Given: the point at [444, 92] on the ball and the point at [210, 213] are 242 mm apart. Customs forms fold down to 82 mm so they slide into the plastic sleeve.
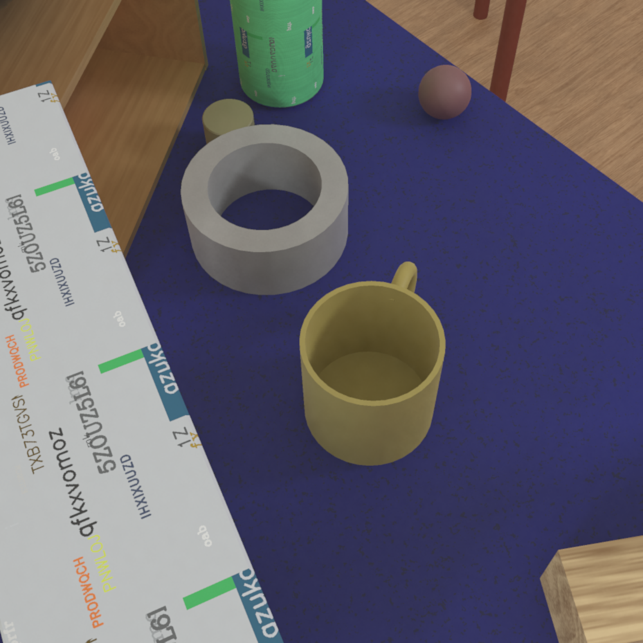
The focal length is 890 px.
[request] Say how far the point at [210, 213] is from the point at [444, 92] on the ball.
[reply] 242 mm.
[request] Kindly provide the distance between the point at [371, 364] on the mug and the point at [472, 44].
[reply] ~1480 mm.
